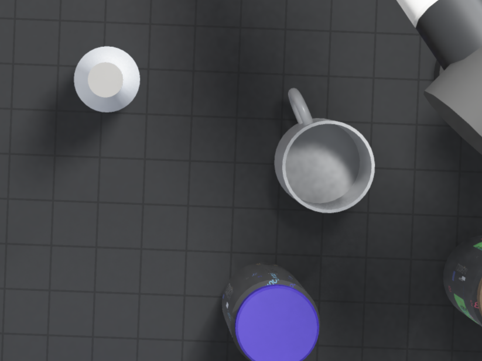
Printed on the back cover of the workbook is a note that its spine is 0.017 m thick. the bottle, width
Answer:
0.06 m
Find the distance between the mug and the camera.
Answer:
1.51 m
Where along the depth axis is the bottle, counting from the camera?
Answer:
1.28 m
